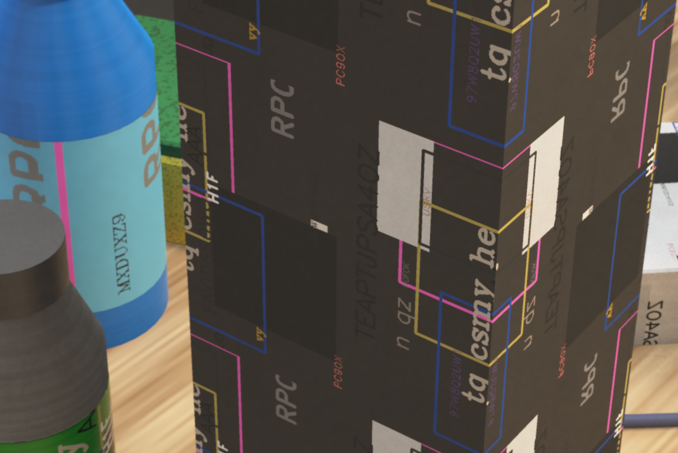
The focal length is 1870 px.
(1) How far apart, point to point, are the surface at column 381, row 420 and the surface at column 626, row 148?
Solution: About 7.6 centimeters, straight-line.
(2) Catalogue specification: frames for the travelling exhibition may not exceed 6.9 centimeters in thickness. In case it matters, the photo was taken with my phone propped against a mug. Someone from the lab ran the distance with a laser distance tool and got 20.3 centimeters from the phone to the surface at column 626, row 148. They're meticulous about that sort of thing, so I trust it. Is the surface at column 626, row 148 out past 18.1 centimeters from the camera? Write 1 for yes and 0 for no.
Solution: 1
